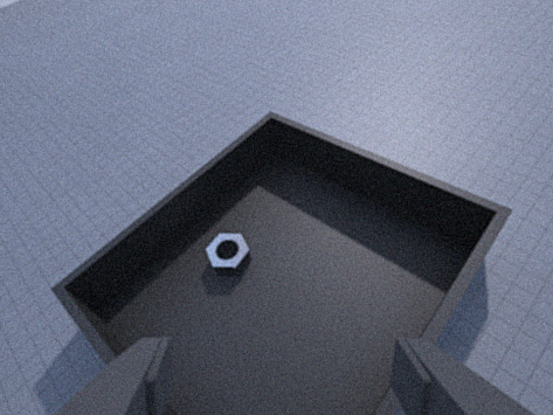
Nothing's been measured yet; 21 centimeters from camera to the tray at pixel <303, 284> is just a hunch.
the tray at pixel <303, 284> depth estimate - 21.7 centimeters
